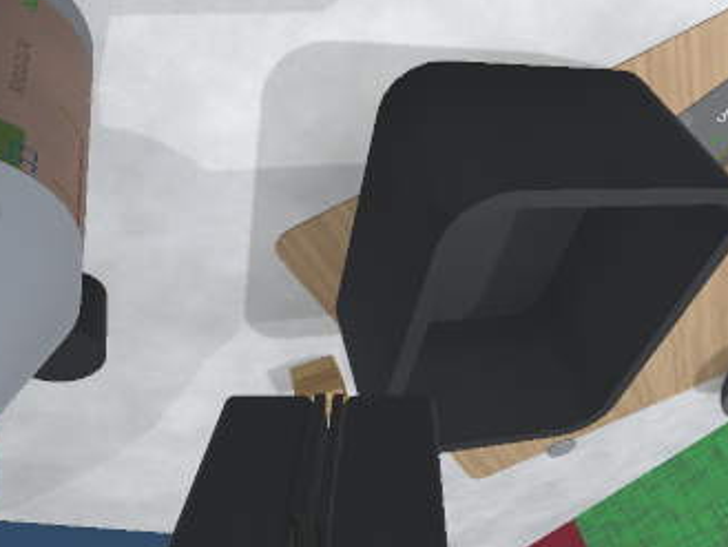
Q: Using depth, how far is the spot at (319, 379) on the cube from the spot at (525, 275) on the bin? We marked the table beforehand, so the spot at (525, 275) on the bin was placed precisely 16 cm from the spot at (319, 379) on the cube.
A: 16 cm
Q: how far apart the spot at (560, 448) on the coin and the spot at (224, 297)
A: about 43 cm
